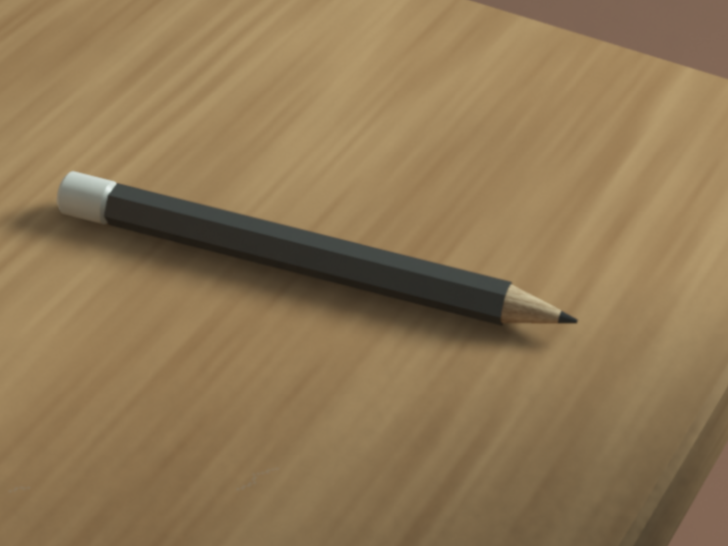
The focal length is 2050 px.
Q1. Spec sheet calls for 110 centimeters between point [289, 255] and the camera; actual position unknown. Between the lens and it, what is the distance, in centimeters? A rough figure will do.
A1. 46

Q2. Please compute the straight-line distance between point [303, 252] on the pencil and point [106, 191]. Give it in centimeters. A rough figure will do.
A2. 5

